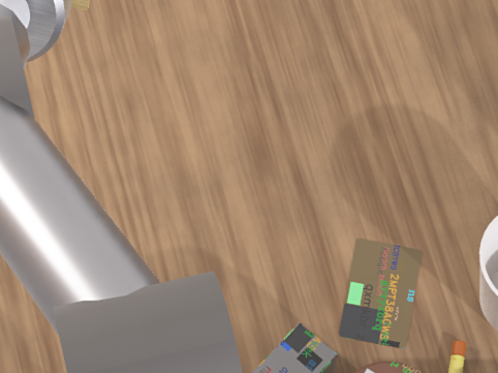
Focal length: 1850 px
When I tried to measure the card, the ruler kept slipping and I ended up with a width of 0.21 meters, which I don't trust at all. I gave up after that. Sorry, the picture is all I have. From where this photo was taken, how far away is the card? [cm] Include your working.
True size ≈ 5.4 cm
Endpoints: (347, 287), (413, 299)
Size in the image = √((413 - 347)² + (299 - 287)²) = 67 px
Depth = focal length × true size / size in the image = 1850 × 5.4 / 67 = 149.1 cm
